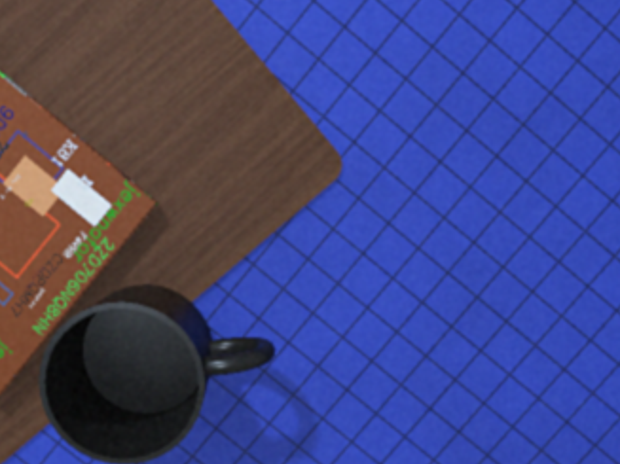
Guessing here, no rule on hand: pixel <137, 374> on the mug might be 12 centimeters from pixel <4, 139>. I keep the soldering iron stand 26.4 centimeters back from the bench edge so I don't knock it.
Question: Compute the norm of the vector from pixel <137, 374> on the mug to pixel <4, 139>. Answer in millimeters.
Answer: About 158 millimeters.

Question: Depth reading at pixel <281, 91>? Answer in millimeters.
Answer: About 387 millimeters.

